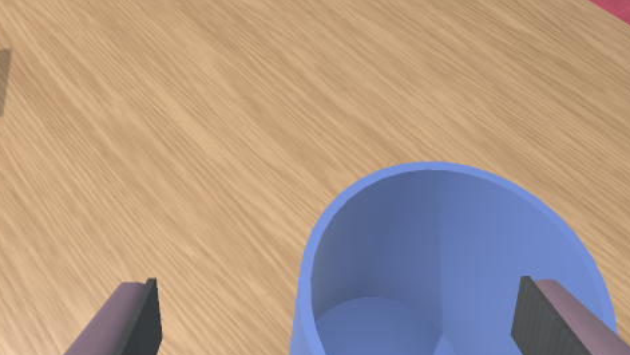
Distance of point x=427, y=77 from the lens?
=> I'd estimate 331mm.
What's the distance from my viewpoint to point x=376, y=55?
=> 338mm from the camera.
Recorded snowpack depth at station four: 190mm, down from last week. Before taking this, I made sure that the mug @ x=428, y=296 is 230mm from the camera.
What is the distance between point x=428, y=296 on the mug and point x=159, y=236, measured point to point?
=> I get 134mm.
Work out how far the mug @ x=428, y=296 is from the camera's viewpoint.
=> You said it's 230mm.
